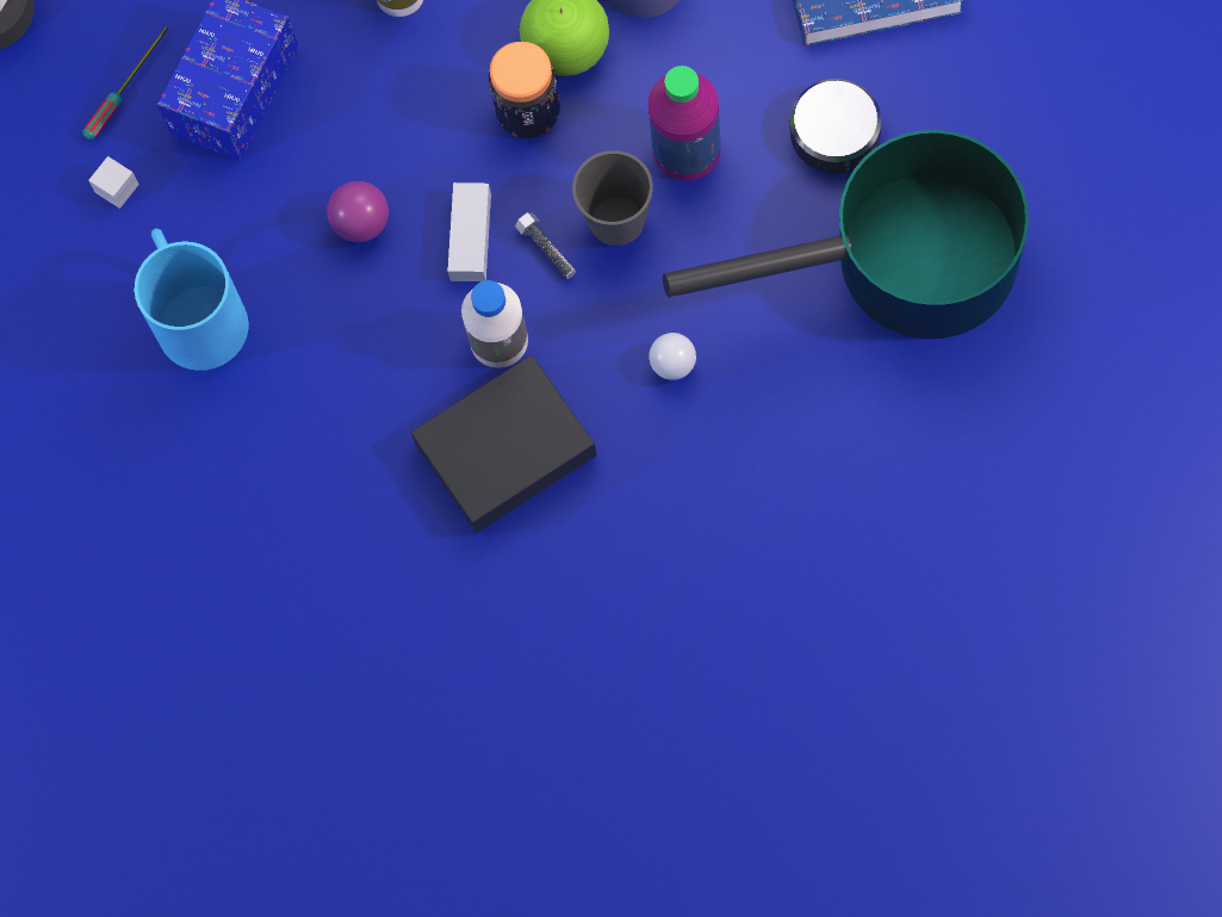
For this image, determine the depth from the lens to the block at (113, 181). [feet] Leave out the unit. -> 9.4
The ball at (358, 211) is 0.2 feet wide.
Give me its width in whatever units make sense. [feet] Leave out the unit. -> 0.2
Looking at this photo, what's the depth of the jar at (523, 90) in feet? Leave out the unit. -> 10.2
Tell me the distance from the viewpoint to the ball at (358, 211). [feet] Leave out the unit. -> 10.2
